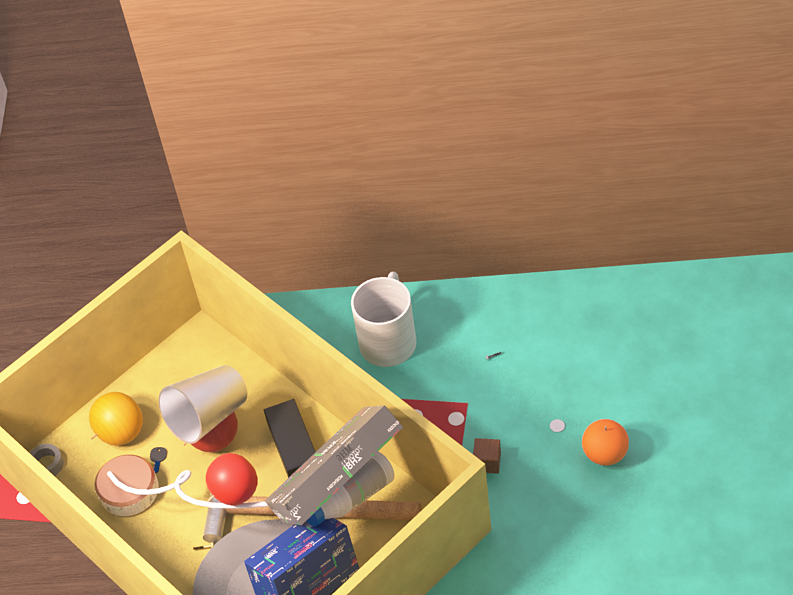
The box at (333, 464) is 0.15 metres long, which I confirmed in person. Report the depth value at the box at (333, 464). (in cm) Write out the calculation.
True size ~ 15.0 cm (given)
Edge pixels: (278, 517), (389, 411)
Size in the image = sqrt((389 - 278)**2 + (517 - 411)**2) = 153 px
Focal length ~ 1720 px
Distance from the camera = focal length * true size / size in the image = 1720 * 15.0 / 153 = 168.6 cm
